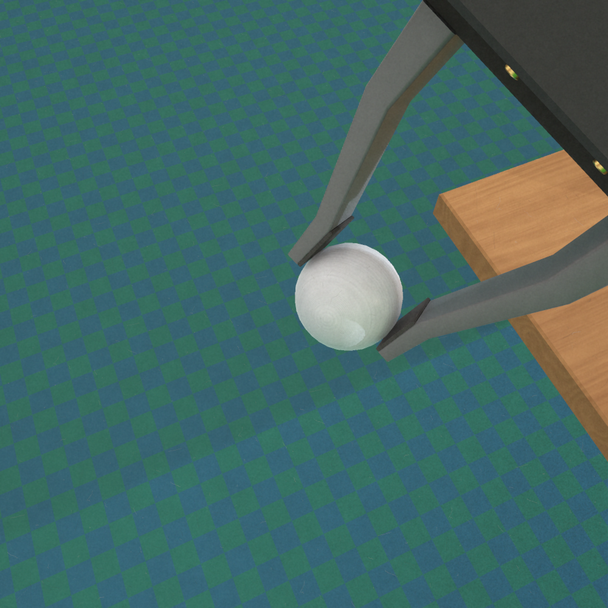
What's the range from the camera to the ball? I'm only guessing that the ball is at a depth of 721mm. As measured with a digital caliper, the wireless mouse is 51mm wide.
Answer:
201mm
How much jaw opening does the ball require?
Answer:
41mm
